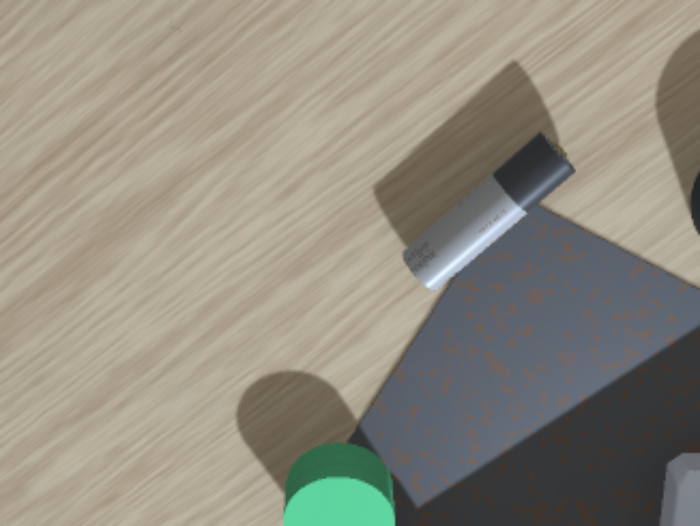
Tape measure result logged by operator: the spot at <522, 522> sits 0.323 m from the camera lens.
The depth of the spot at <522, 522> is 0.323 m.
